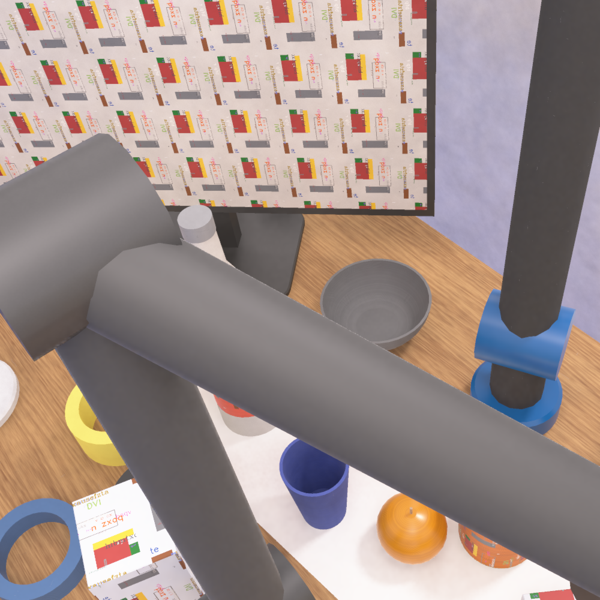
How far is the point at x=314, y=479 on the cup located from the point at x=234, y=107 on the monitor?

about 40.9cm

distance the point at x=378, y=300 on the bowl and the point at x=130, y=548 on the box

about 47.2cm

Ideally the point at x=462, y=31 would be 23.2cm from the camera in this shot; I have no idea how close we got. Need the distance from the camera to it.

about 121.1cm

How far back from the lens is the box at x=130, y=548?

about 59.3cm

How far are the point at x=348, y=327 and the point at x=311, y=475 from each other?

about 21.3cm

